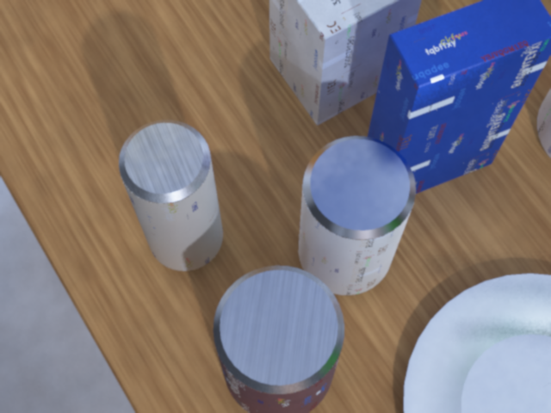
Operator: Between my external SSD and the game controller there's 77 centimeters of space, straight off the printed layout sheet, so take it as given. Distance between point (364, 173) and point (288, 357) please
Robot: About 11.5 centimeters.
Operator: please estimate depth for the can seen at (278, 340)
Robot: About 48.7 centimeters.
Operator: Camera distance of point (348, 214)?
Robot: About 50.3 centimeters.
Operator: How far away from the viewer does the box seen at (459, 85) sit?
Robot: About 49.4 centimeters.
